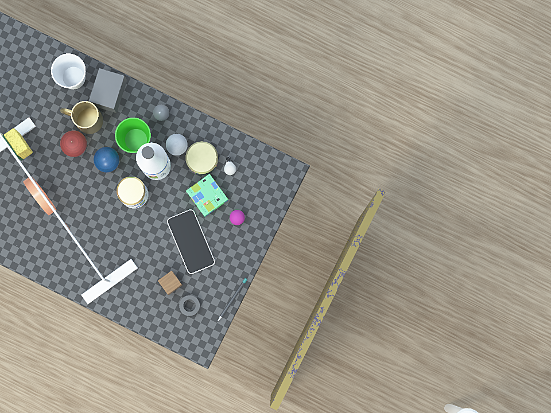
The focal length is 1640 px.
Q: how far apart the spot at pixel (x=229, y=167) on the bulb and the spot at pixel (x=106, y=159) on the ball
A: 0.3m
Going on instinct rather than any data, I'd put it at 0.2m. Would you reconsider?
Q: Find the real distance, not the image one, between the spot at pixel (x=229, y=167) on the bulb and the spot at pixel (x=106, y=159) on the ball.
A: 0.3m
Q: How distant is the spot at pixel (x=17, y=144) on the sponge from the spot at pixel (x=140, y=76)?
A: 1.1m
